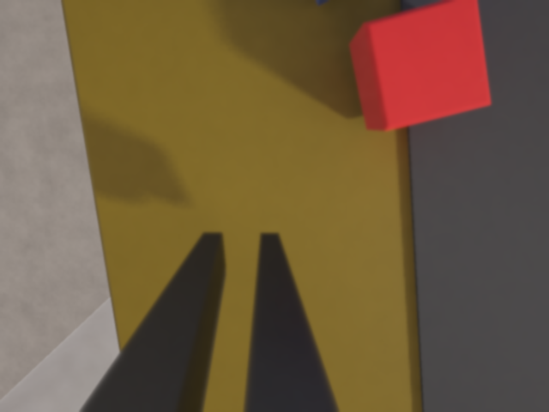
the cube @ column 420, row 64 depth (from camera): 8 centimetres
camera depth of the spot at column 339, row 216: 11 centimetres
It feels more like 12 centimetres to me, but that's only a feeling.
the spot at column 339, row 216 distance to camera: 11 centimetres
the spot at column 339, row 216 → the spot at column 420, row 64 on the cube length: 5 centimetres
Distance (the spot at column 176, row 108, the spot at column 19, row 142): 100 centimetres
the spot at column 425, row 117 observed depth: 8 centimetres
